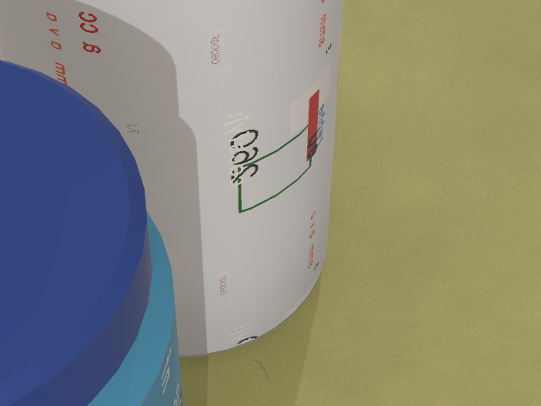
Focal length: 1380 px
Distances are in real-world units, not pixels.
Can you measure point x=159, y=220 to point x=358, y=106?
My estimate is 103 mm.
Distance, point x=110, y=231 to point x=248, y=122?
About 79 mm, straight-line.
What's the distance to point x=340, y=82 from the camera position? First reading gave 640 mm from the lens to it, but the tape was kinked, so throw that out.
That's 355 mm.
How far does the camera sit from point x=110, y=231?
About 168 mm.
